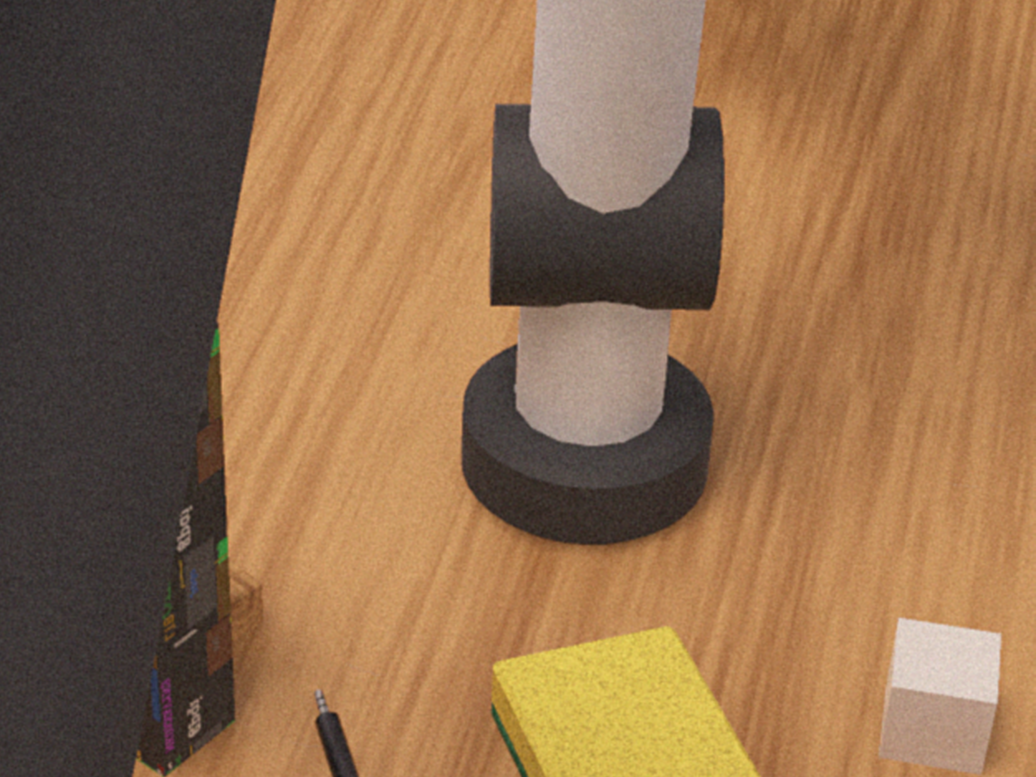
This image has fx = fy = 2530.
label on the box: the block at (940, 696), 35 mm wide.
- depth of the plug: 848 mm
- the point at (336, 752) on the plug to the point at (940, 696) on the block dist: 199 mm
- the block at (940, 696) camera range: 828 mm
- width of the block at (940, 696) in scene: 35 mm
